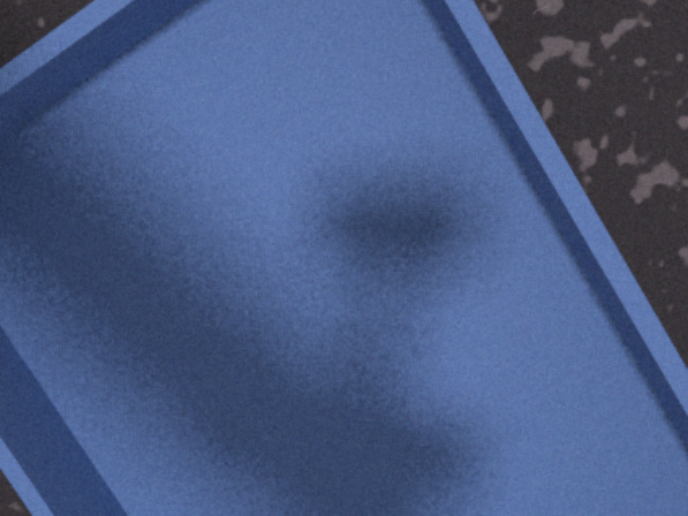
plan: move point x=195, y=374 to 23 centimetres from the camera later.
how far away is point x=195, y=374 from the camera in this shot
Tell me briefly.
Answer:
Seen from the camera, point x=195, y=374 lies at a depth of 30.1 centimetres.
